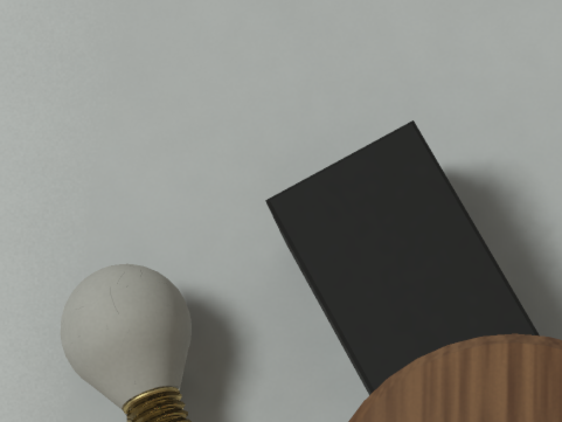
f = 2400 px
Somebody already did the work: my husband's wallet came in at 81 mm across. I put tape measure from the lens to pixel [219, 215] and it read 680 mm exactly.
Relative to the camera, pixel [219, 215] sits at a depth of 680 mm.
